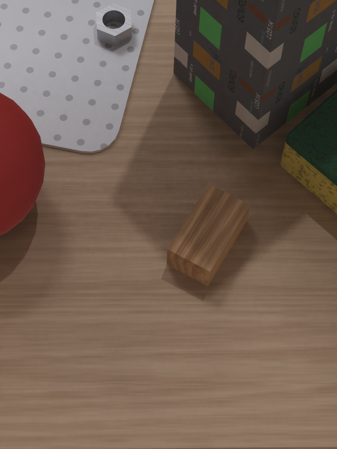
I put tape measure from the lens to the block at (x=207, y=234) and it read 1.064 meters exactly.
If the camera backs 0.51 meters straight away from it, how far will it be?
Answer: 1.574 meters
